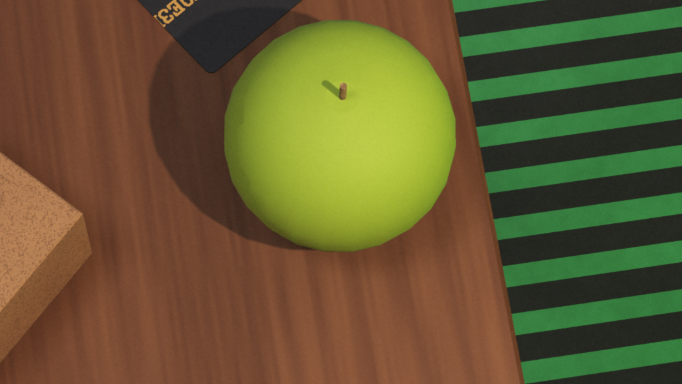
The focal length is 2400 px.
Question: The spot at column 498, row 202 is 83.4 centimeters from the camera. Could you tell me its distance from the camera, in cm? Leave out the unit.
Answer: 83.4

